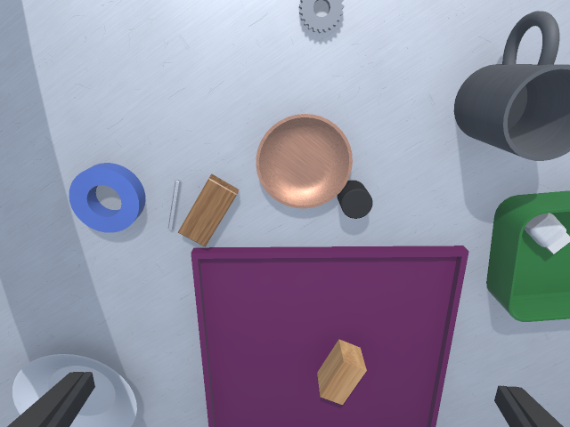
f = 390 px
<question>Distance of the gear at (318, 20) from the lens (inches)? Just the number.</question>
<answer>12.6</answer>
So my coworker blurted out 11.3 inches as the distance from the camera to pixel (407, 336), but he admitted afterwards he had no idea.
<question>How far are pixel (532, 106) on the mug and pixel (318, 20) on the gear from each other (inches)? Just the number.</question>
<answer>8</answer>
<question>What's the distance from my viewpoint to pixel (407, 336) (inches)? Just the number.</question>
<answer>17.5</answer>
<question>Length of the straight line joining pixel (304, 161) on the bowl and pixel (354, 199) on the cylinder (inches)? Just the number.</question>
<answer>2.4</answer>
